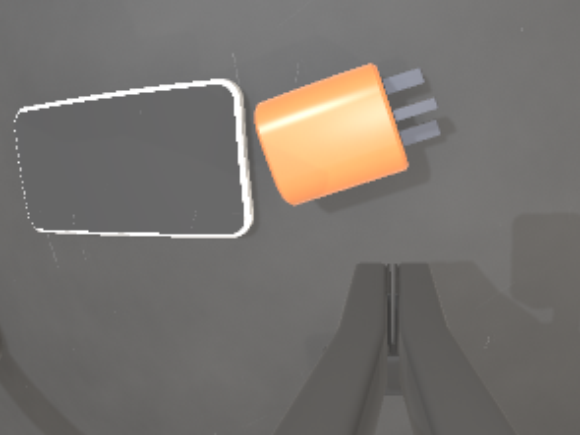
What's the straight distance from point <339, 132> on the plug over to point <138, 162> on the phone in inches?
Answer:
4.1 in.
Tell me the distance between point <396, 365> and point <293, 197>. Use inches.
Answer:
3.9 in.
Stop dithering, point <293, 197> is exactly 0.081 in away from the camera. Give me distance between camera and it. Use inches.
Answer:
0.081 in can't be right. It looks like about 6.1 in.
